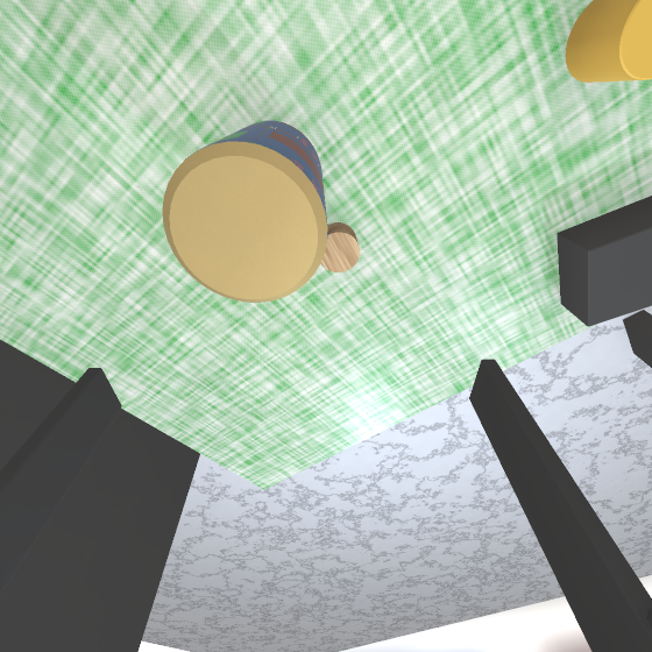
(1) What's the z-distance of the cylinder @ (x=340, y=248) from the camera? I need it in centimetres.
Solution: Approx. 24 cm
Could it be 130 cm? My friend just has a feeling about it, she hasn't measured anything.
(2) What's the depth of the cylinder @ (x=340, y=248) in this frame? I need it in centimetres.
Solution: Approx. 24 cm
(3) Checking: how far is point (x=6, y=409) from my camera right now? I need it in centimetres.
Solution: Approx. 46 cm
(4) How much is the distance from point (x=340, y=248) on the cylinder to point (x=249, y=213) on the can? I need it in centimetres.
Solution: Approx. 12 cm
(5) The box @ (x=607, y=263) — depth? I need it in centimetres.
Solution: Approx. 24 cm
